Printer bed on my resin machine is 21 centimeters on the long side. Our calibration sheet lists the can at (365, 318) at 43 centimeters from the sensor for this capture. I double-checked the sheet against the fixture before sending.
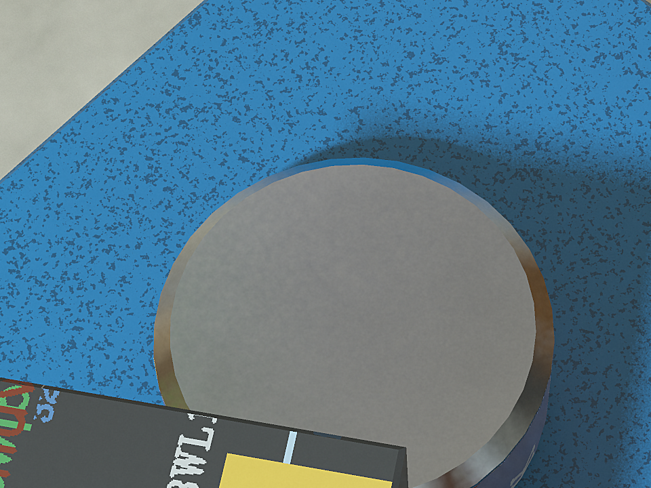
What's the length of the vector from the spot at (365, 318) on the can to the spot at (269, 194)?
4 centimeters.
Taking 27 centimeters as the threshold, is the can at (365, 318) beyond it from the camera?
Yes.
